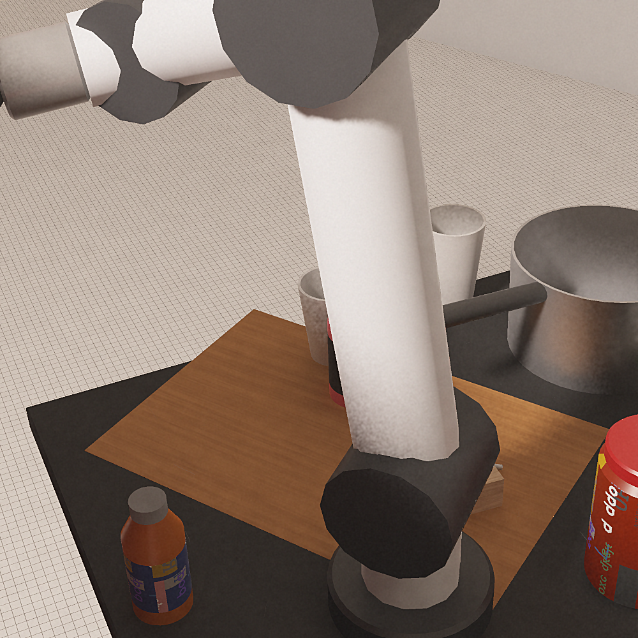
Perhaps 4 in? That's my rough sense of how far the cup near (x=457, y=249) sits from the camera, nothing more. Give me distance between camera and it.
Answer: 49 in
